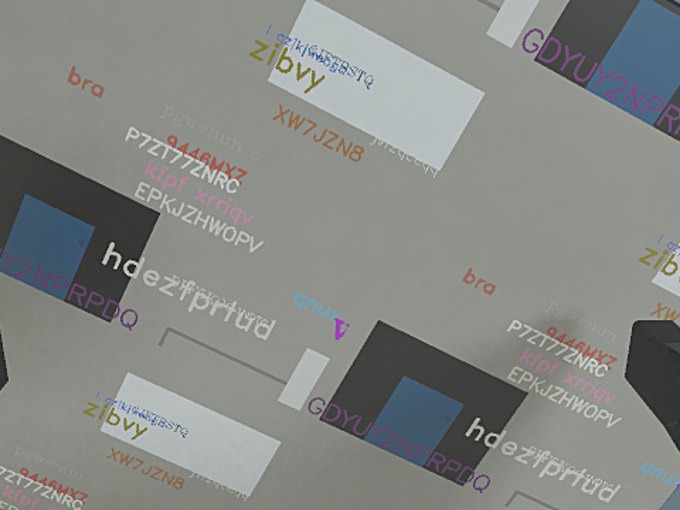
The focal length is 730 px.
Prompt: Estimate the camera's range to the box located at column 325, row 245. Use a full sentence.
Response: The z-distance from the camera to the box located at column 325, row 245 is 6 inches.

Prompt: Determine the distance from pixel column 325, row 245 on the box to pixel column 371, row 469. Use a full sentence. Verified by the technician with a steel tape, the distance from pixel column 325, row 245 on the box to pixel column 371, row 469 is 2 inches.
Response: The segment joining pixel column 325, row 245 on the box and pixel column 371, row 469 has a length of 2 inches.

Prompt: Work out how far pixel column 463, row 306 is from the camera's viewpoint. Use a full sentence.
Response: The distance from the camera to pixel column 463, row 306 is 6 inches.

